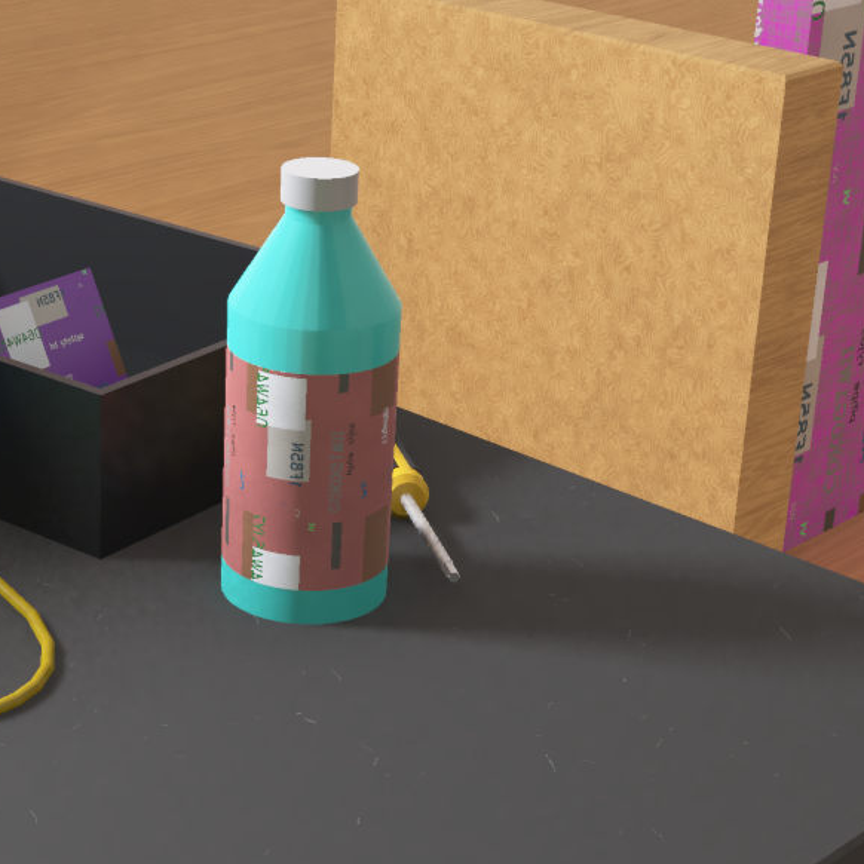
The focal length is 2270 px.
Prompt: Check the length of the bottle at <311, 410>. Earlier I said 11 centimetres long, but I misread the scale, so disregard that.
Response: around 18.5 centimetres

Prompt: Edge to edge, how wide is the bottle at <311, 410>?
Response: around 6.7 centimetres

